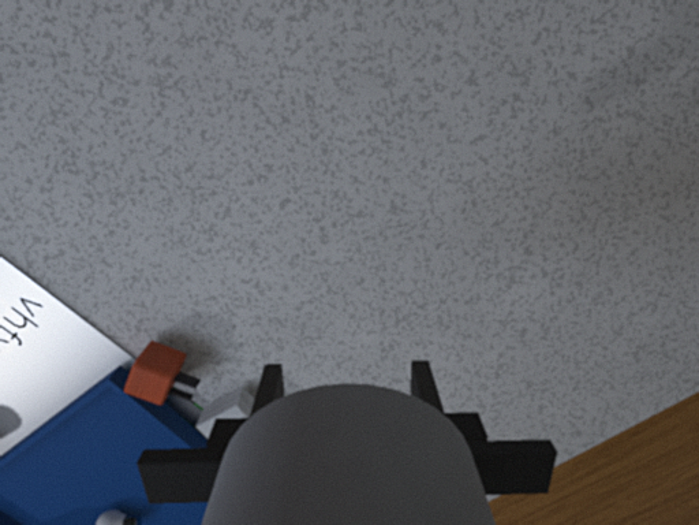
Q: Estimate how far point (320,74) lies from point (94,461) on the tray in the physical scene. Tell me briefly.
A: Point (94,461) on the tray and point (320,74) are 36.5 centimeters apart.
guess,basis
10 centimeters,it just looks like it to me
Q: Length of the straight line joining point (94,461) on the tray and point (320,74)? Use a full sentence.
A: Going straight from point (94,461) on the tray to point (320,74) covers 36.5 centimeters.
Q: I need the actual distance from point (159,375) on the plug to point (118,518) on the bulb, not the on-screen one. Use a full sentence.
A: Measured point to point, point (159,375) on the plug and point (118,518) on the bulb are 18.2 centimeters apart.
